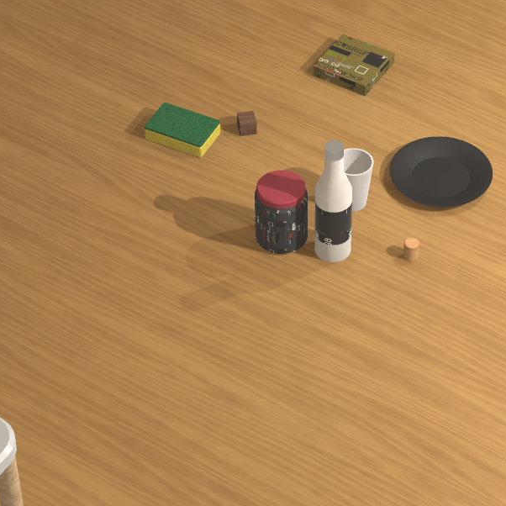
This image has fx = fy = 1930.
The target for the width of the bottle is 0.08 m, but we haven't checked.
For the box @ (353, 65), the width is 0.12 m.
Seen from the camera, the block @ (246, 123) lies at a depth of 3.38 m.
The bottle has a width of 0.06 m.
